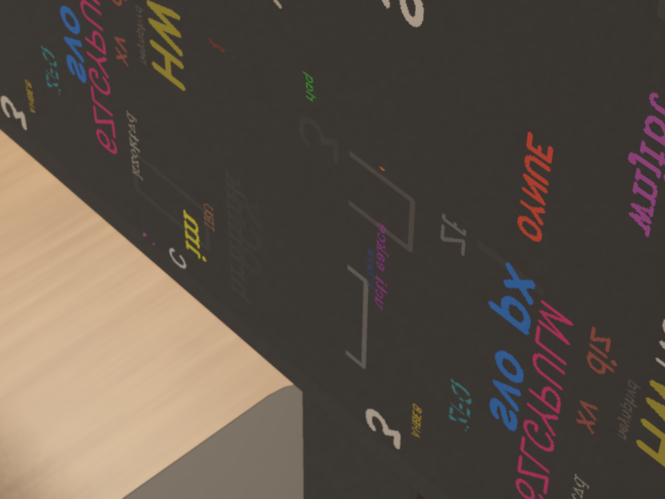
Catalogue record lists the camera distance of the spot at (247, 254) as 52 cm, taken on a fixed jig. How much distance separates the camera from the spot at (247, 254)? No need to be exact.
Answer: 52 cm
